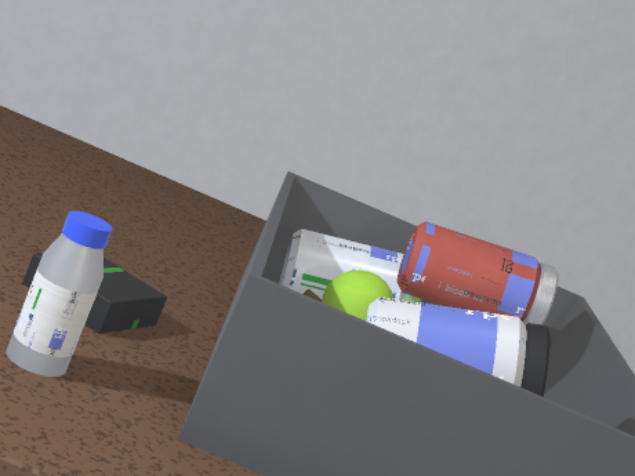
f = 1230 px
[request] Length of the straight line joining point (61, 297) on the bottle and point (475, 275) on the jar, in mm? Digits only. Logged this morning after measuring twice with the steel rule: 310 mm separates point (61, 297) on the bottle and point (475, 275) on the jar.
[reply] 310
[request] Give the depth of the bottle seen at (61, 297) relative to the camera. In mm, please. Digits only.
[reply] 636
